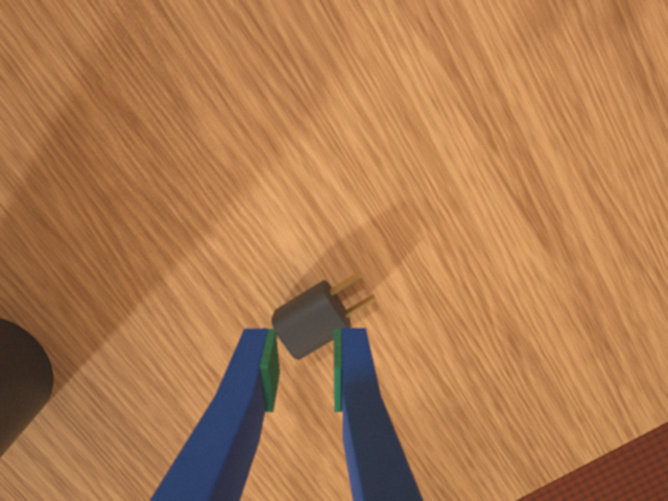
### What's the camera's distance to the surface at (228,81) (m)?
0.171

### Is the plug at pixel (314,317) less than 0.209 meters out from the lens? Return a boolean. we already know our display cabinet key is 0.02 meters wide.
true

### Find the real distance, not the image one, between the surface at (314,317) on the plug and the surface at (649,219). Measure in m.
0.164

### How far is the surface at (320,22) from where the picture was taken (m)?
0.167

